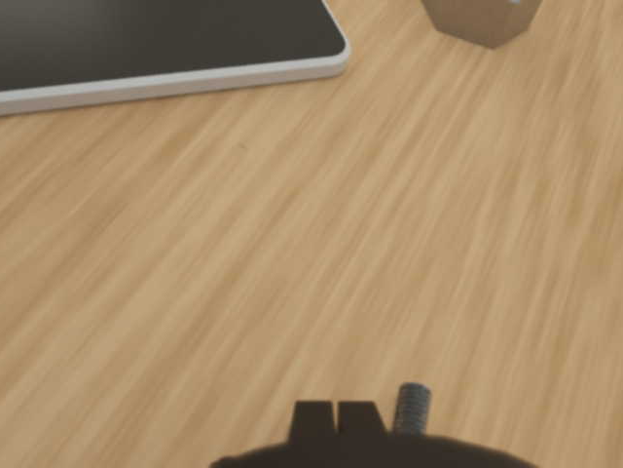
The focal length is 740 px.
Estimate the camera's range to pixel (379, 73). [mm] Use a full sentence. The depth of pixel (379, 73) is 251 mm.
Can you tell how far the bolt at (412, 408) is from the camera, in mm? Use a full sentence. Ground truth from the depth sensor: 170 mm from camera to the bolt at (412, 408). The depth at the bolt at (412, 408) is 170 mm.
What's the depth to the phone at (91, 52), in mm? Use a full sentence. The distance between the lens and the phone at (91, 52) is 221 mm.
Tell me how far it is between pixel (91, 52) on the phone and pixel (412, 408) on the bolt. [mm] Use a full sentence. A string stretched from pixel (91, 52) on the phone to pixel (412, 408) on the bolt would measure 140 mm.
